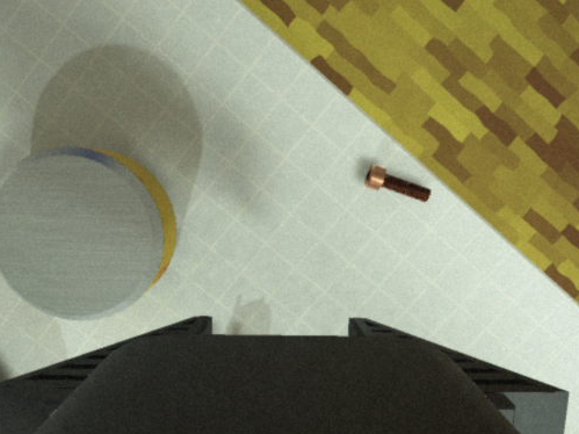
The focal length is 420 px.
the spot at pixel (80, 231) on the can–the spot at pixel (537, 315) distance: 25.1 centimetres
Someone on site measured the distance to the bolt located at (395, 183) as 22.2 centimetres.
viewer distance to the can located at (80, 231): 19.5 centimetres
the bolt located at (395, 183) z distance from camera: 22.2 centimetres
